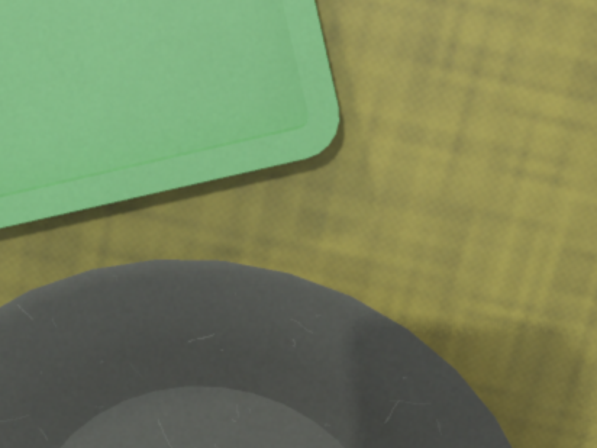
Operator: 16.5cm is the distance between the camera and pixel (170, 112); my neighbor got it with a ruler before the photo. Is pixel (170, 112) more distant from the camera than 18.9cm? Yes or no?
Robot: no
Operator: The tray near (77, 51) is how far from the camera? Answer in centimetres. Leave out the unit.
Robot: 16.3
